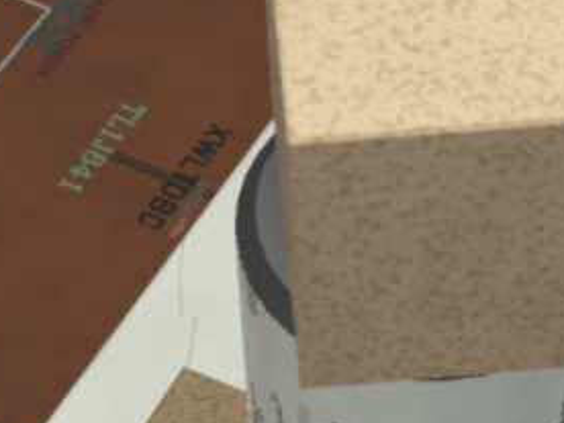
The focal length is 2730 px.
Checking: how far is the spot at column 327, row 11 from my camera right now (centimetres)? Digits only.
45.1
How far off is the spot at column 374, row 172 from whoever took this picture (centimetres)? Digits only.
44
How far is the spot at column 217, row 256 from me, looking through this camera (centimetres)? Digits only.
78.5
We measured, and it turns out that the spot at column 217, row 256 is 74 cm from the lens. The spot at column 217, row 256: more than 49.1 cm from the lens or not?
Yep.
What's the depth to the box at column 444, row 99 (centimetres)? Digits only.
41.2
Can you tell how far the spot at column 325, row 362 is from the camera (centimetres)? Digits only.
45.2
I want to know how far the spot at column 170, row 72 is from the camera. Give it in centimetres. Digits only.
169.5
